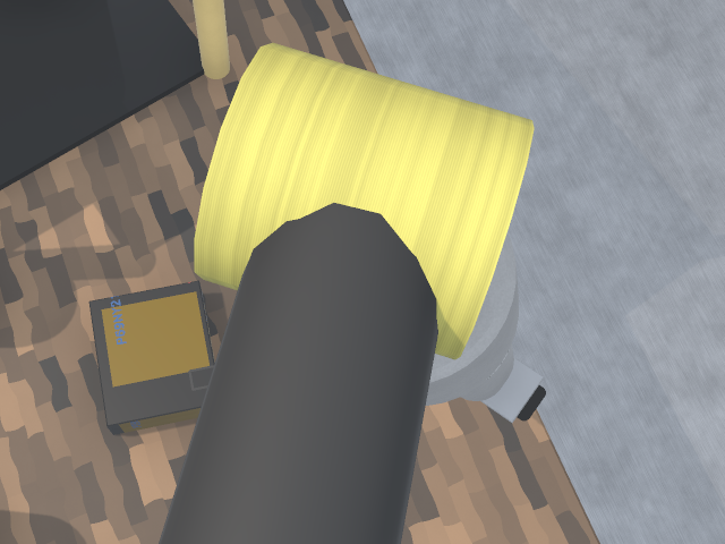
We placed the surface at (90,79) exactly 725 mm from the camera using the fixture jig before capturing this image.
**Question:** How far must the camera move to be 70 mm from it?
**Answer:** 655 mm.

